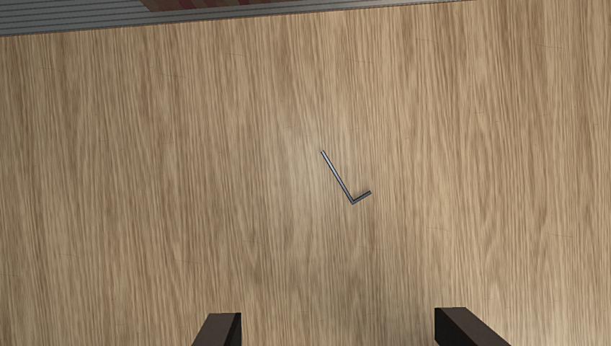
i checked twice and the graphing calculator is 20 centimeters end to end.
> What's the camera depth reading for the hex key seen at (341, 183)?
39 centimeters
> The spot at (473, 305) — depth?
40 centimeters
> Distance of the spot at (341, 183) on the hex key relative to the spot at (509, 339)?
24 centimeters
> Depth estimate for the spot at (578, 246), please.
40 centimeters
